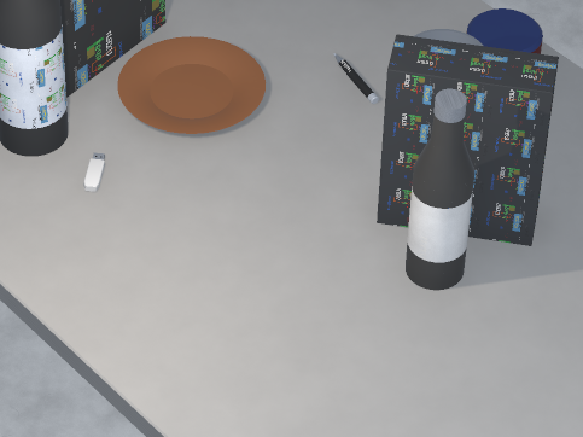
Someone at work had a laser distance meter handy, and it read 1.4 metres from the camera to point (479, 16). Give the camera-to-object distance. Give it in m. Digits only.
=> 1.4
